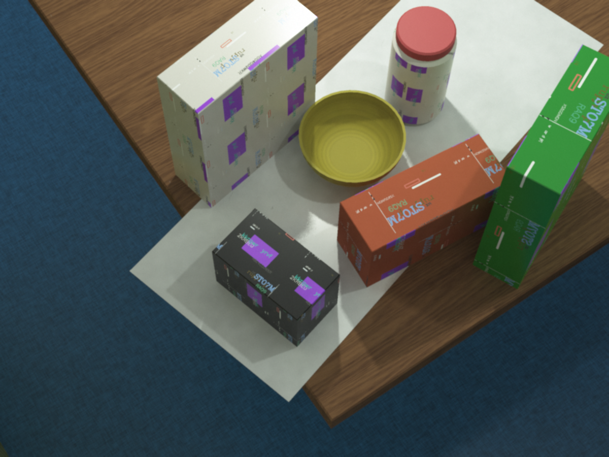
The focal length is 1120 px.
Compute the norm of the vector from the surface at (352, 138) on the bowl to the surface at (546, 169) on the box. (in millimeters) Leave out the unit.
320
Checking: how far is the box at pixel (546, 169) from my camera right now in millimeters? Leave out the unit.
1043
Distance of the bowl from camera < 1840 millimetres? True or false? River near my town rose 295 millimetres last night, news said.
True
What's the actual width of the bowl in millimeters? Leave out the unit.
121
